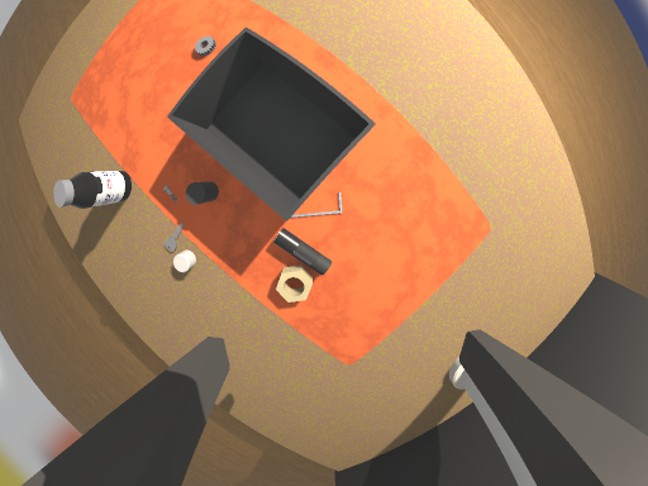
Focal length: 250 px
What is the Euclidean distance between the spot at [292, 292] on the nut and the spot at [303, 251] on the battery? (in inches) 2.3 inches
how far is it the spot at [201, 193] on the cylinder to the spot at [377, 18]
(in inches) 12.3 inches
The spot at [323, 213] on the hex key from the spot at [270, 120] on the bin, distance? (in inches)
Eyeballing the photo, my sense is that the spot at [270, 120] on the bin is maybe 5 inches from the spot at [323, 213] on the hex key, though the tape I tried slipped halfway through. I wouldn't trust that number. 4.9 inches
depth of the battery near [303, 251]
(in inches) 11.1 inches
